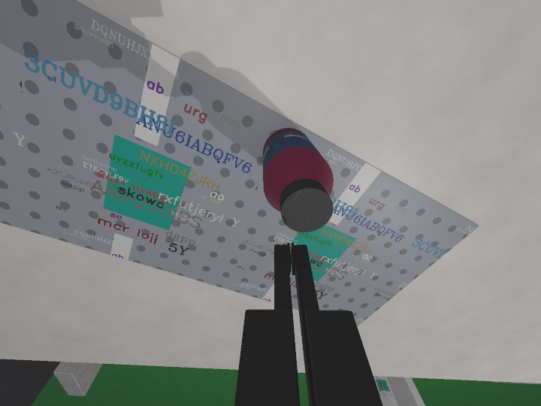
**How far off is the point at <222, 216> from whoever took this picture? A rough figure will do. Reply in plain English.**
It's roughly 25cm from the lens.

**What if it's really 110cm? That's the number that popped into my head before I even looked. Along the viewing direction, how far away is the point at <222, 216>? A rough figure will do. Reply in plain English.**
Somewhere near 25cm.

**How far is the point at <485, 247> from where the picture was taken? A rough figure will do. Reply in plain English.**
Estimated at 30cm.

